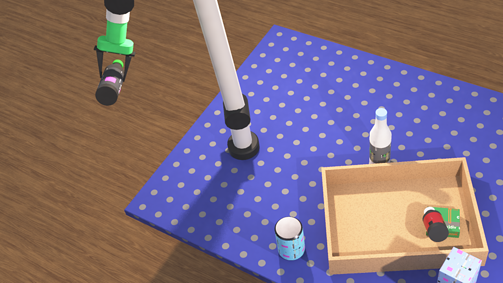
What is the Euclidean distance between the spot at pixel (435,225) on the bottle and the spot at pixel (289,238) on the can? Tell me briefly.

approx 0.37 metres

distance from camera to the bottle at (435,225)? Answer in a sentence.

The bottle at (435,225) sits about 1.75 metres away.

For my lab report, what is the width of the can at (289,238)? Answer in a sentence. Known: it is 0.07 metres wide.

That's given as 0.07 metres.

